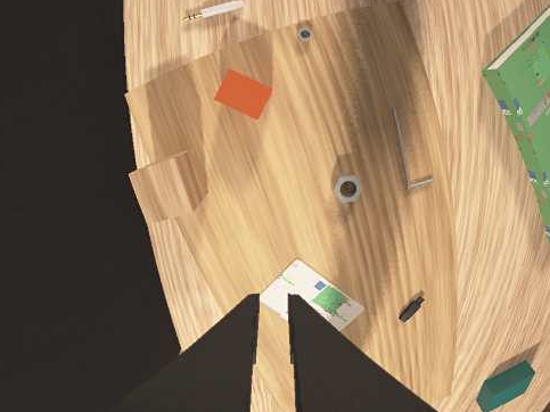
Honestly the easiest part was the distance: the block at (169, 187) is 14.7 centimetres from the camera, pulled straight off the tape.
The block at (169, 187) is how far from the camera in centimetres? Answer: 14.7 centimetres.
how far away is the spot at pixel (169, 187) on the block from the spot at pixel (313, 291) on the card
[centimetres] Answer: 12.9 centimetres.
